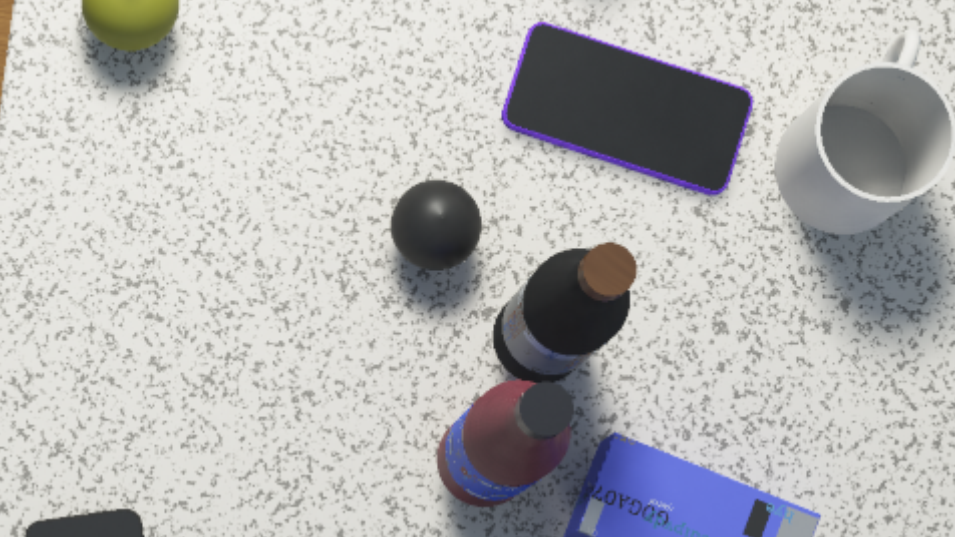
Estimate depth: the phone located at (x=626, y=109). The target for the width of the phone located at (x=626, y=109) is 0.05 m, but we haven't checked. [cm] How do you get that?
True span ≈ 7.3 cm
Edge pixels: (610, 161), (645, 54)
Span in pixels = √((645 − 610)² + (161 − 54)²) = 113 px
Focal length ≈ 2900 px
Depth = focal length × true span / span in pixels = 2900 × 7.3 / 113 = 187.3 cm
